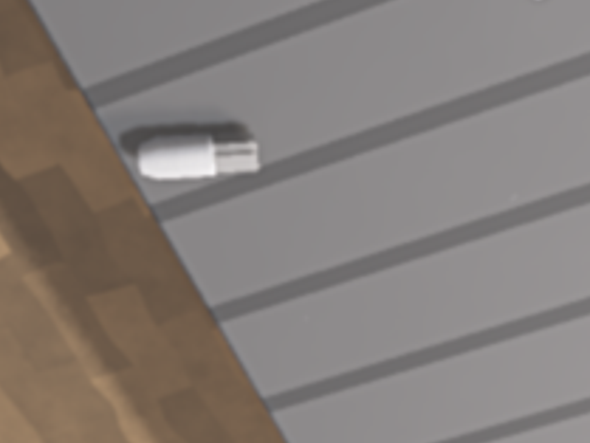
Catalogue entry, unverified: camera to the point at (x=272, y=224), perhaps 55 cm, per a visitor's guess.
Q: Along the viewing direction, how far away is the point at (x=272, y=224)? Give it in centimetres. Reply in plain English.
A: It's roughly 45.8 cm from the lens.
